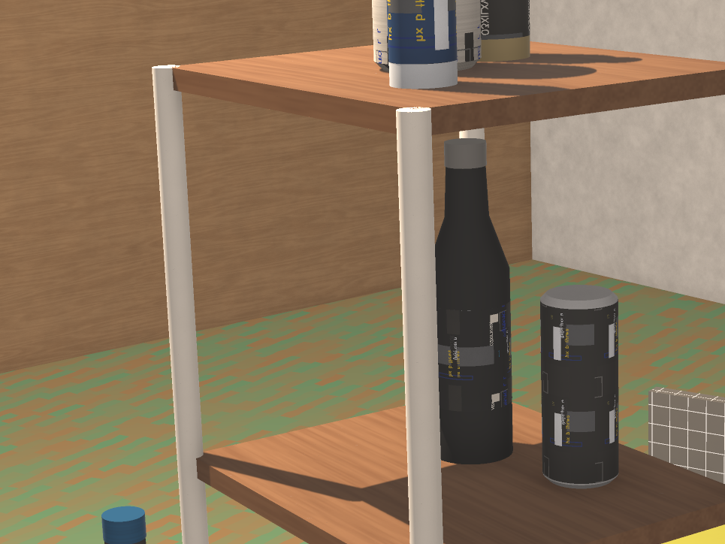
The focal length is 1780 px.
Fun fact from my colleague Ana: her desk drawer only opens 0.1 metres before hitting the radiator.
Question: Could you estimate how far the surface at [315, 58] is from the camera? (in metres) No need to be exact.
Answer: approx. 1.3 metres

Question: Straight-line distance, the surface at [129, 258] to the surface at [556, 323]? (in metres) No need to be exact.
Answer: approx. 4 metres

